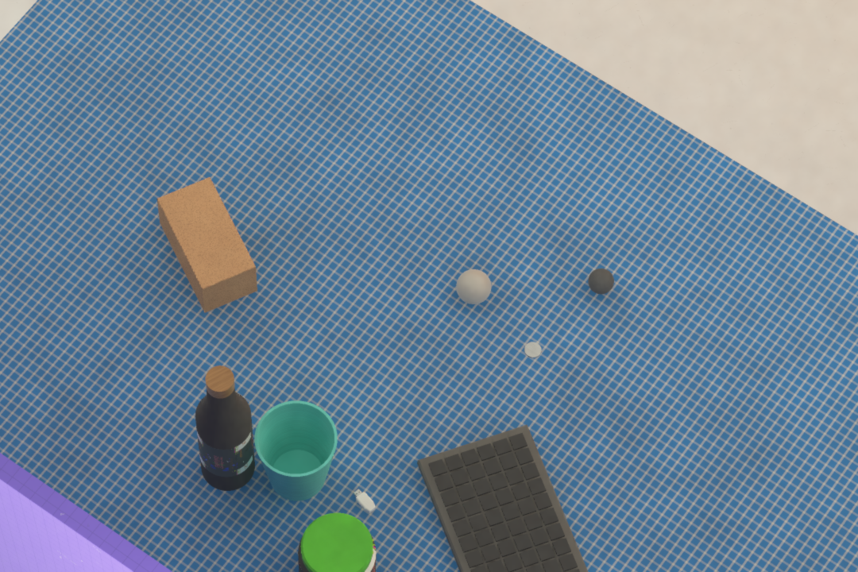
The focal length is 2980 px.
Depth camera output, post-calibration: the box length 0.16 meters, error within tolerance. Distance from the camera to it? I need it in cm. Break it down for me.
Physical size = 16.0 cm (your figure)
Endpoints: (179, 189), (235, 300)
Apparent size = √((235 − 179)² + (300 − 189)²) = 124 px
Distance from the camera = focal length × physical size / apparent size = 2980 × 16.0 / 124 = 384.5 cm
